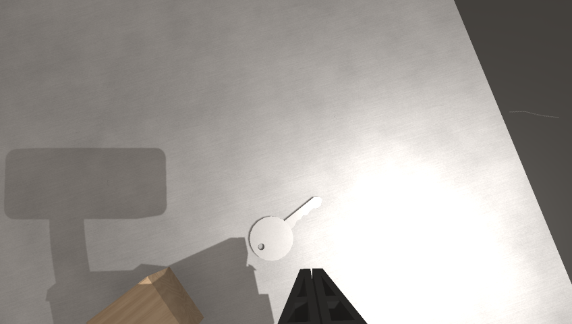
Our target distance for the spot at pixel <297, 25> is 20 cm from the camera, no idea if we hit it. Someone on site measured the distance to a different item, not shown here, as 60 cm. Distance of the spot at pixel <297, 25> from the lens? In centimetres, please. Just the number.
24.1

